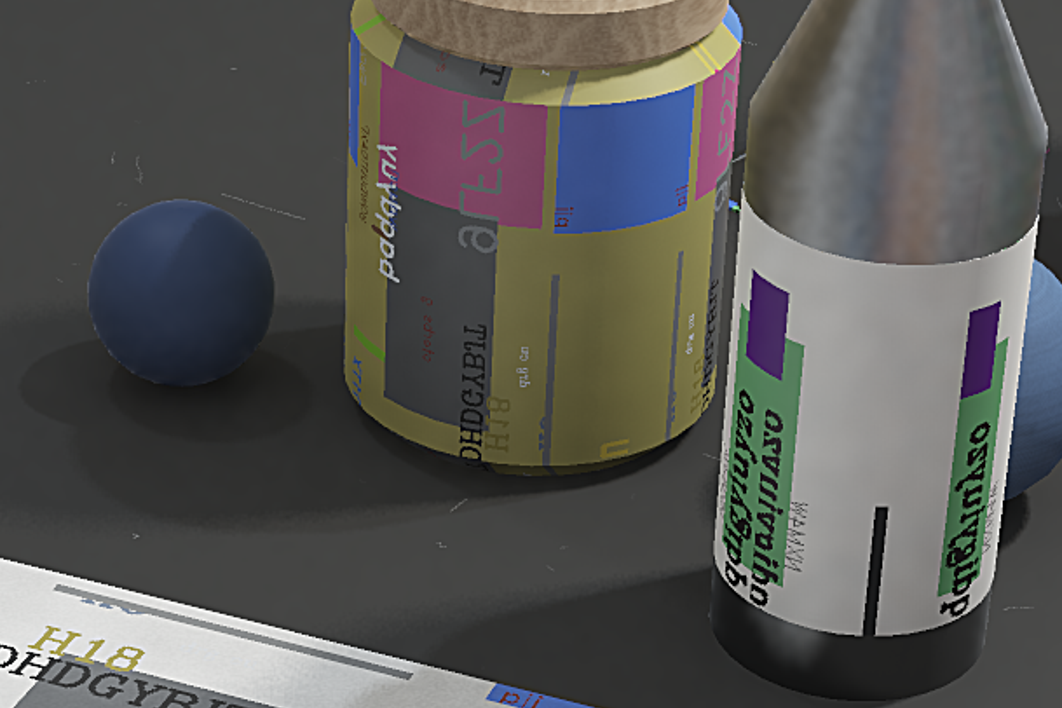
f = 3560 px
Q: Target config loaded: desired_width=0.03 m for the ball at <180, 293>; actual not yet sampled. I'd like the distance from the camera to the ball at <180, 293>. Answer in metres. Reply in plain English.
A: The depth is 0.741 meters.
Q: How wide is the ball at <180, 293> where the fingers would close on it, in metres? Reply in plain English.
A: It measures about 0.039 meters.
